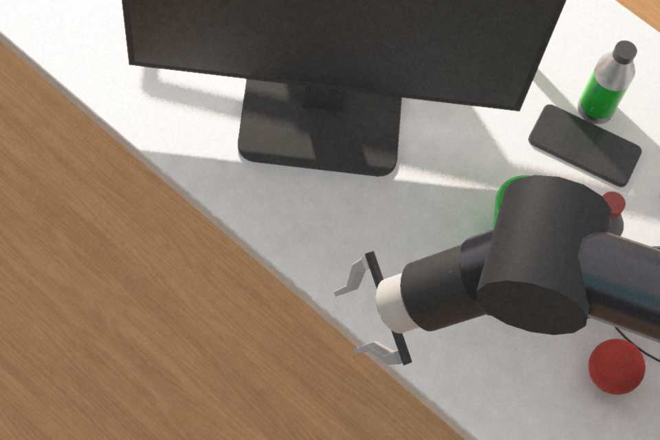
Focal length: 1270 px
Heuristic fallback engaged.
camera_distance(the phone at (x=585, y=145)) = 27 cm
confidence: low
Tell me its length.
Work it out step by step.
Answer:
Distance: about 177.2 cm
Edge pixels: (536, 122), (633, 168)
Apparent size = sqrt((633 - 536)^2 + (168 - 122)^2) = 107 px
True size = distance * apparent size / focal length = 177.2 * 107 / 1270 = 14.9 cm
